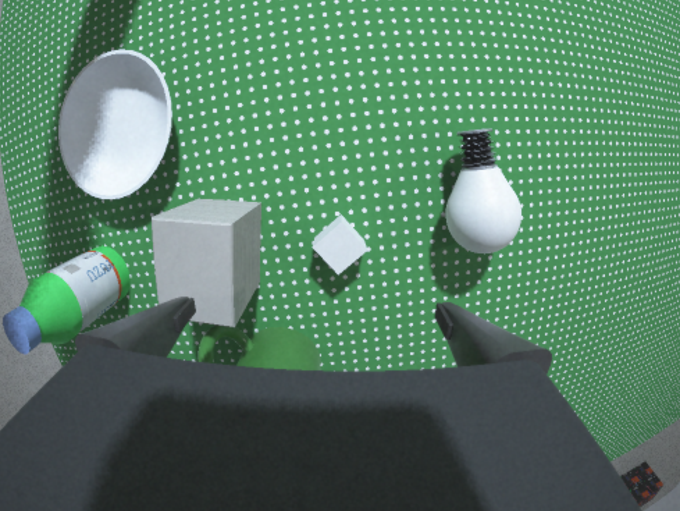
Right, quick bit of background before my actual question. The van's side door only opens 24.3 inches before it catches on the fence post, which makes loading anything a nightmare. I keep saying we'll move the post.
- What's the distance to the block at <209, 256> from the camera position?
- Around 6.8 inches.
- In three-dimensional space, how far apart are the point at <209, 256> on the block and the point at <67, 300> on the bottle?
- About 4.8 inches.
